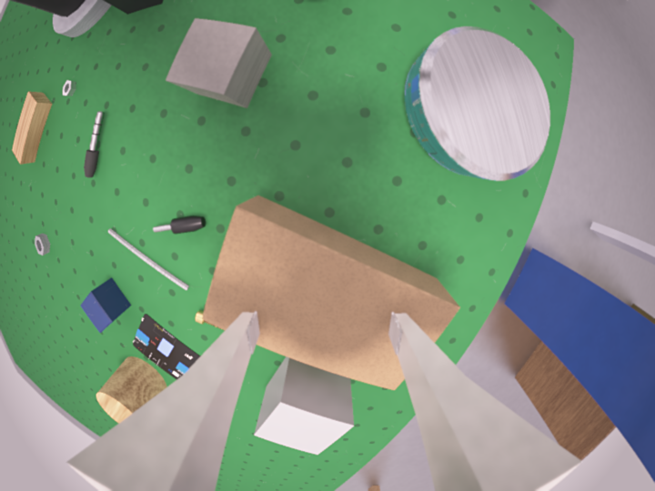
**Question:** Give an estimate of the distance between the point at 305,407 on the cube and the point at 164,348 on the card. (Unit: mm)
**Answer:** It comes to 139 mm.

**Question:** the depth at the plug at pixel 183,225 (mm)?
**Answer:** The plug at pixel 183,225 sits about 144 mm away.

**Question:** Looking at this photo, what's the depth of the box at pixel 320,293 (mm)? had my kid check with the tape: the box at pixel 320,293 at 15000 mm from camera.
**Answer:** About 124 mm, going by the photo. Is 15000 mm a typo?

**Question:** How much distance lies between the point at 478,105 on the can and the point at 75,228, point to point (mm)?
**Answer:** Around 302 mm.

